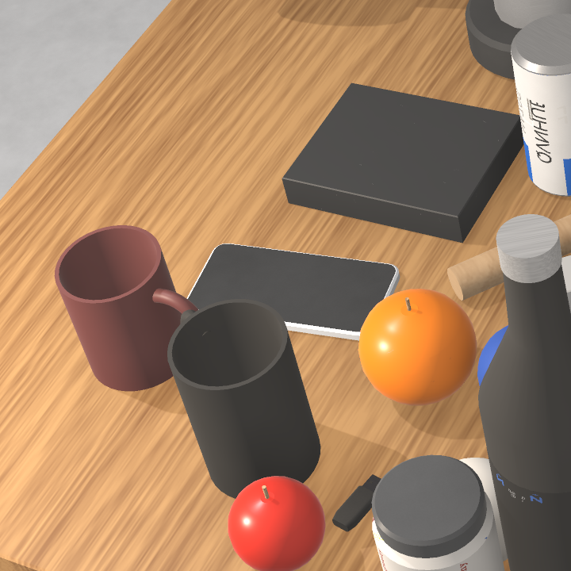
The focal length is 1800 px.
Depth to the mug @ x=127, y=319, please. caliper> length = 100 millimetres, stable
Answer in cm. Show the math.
Actual span ≈ 10.0 cm (as stated)
Endpoints: (99, 228), (162, 382)
Span in pixels = √((162 − 99)² + (382 − 228)²) = 166 px
Distance from the camera = focal length × actual span ÷ span in pixels = 1800 × 10.0 ÷ 166 = 108.4 cm
